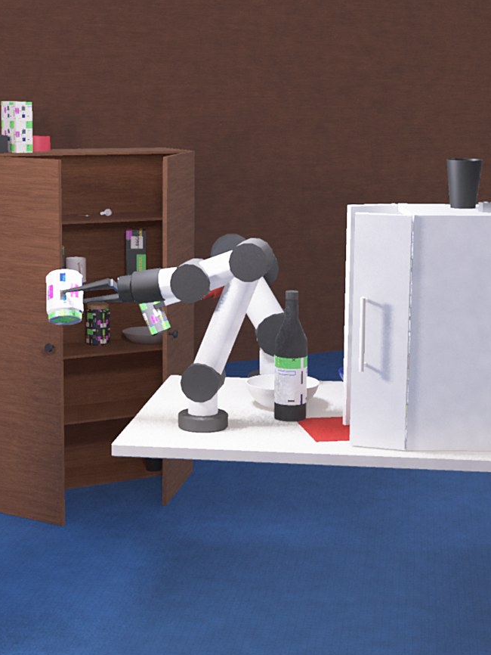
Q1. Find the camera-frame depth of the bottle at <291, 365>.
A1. 3.22 m

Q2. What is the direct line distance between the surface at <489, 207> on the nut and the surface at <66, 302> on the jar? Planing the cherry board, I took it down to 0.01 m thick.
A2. 0.96 m

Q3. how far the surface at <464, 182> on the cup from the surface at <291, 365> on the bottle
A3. 0.58 m

